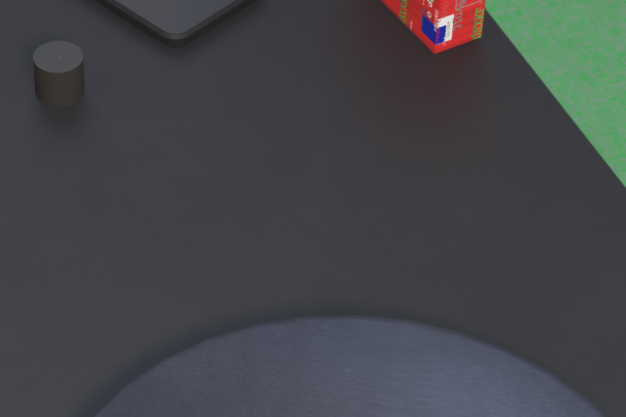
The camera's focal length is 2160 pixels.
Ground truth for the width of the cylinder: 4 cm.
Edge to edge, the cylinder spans 4 cm.
